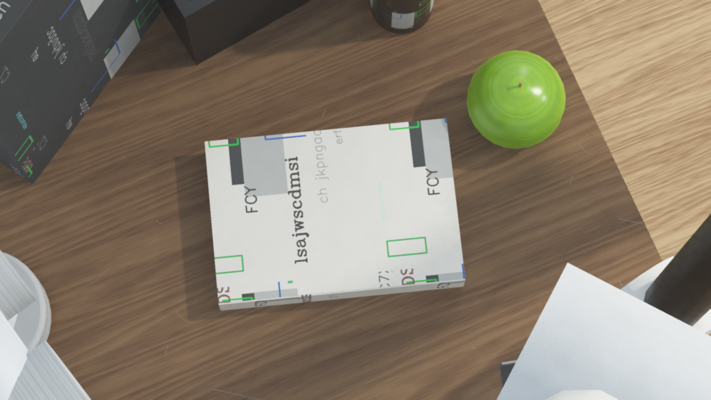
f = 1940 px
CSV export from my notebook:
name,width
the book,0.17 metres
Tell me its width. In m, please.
0.17
